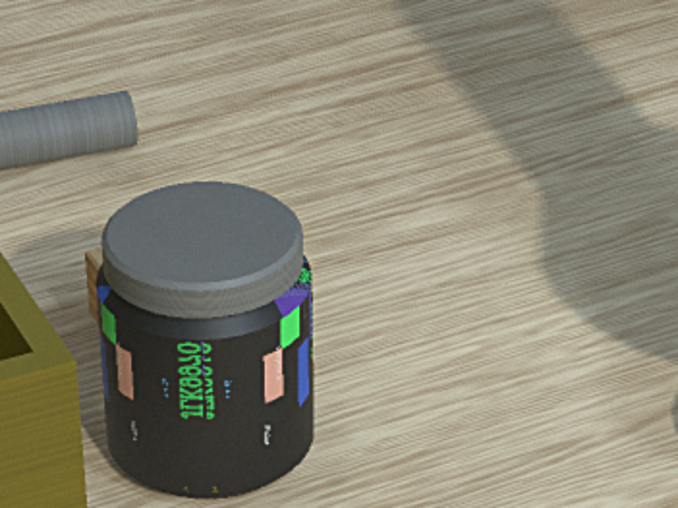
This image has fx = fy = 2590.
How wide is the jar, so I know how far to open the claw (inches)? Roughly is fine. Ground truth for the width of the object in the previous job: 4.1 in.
3 in

